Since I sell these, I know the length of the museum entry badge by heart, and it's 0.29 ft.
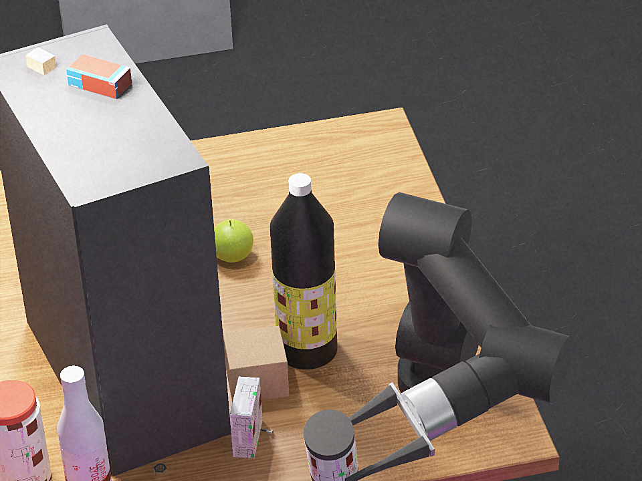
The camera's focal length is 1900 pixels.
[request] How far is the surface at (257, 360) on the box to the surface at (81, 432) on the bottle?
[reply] about 1 ft
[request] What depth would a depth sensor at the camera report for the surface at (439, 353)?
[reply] about 8.5 ft
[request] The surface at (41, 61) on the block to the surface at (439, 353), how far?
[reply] about 2.2 ft
